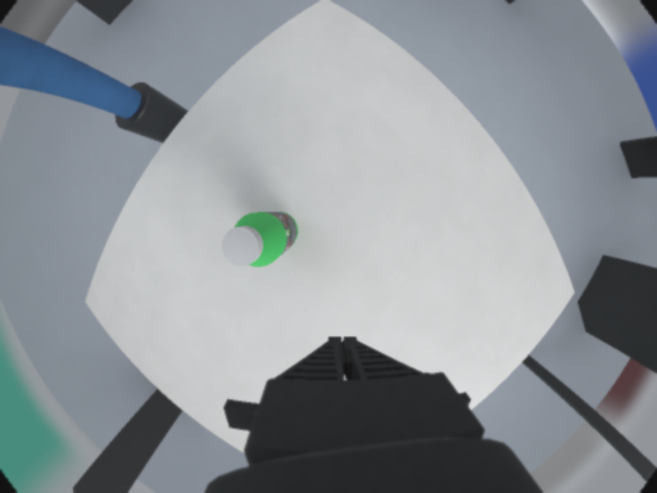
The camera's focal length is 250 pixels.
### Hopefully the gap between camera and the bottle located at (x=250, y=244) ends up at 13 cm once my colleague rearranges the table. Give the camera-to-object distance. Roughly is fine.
Approximately 18 cm

